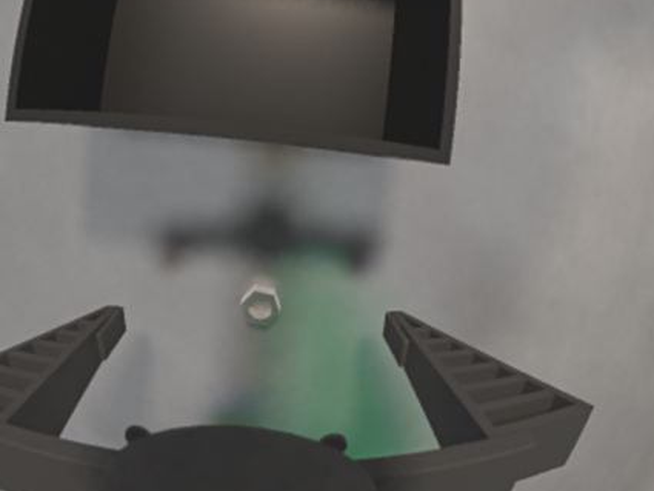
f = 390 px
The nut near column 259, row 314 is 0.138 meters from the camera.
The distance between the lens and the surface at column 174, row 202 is 0.127 meters.
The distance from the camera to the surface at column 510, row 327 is 0.157 meters.
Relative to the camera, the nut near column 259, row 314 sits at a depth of 0.138 meters.
